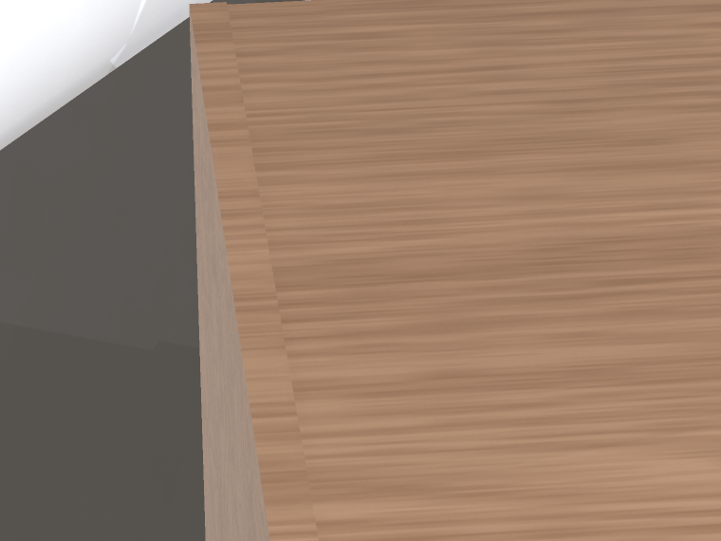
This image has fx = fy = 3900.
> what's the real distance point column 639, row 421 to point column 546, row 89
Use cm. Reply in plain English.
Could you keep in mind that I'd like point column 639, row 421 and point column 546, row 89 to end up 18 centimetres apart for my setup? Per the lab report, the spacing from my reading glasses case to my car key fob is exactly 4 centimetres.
The straight-line distance between point column 639, row 421 and point column 546, row 89 is 16 centimetres.
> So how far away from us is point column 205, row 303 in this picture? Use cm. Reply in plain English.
Point column 205, row 303 is at a depth of 102 centimetres.
